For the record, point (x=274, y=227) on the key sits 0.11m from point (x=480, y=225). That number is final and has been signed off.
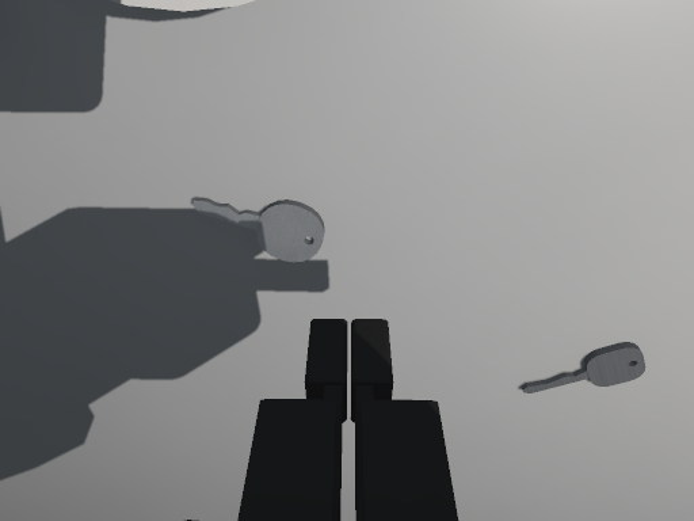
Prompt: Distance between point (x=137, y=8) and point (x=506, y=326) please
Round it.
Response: About 0.25m

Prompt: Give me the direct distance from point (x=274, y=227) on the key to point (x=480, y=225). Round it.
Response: 0.11m

